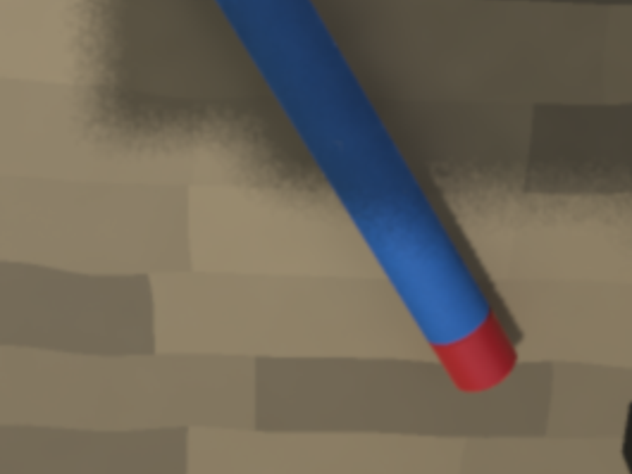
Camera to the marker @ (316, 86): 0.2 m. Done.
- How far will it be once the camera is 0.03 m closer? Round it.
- 0.17 m
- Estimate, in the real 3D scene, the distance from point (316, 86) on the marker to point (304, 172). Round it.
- approx. 0.03 m
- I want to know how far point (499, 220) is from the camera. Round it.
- approx. 0.23 m
